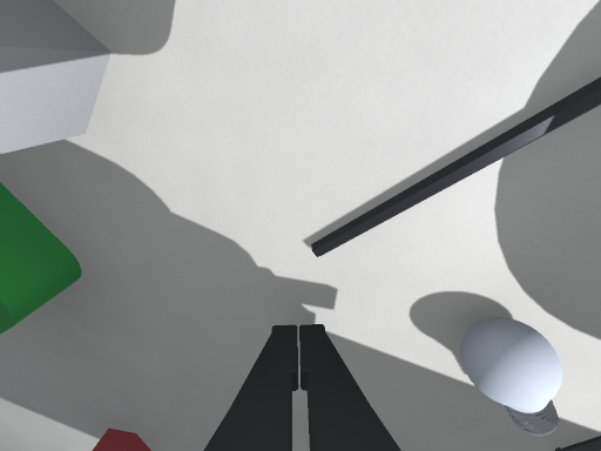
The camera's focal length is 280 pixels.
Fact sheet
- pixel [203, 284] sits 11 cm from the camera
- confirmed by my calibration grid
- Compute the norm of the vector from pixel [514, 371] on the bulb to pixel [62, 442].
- 38.5 cm.
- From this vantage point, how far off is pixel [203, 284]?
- 11 cm.
